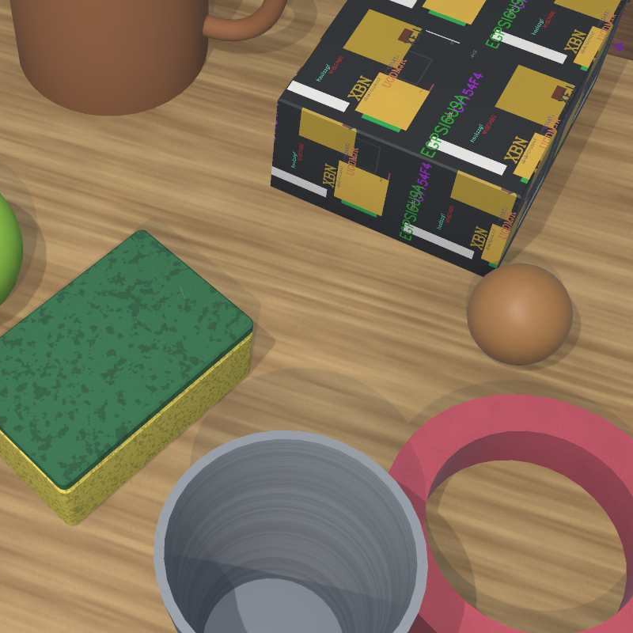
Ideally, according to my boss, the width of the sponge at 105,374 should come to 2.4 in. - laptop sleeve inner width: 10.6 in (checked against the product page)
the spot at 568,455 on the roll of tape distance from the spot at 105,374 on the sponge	6.8 in
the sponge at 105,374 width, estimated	2.8 in
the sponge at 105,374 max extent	4 in
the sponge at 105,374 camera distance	17.8 in
